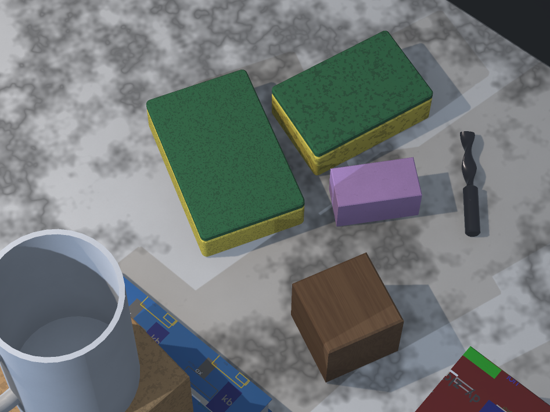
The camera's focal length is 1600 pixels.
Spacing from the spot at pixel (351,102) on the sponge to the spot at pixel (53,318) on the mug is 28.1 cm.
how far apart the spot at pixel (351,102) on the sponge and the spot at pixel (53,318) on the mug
It comes to 28.1 cm.

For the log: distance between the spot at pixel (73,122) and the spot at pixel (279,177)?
It comes to 15.9 cm.

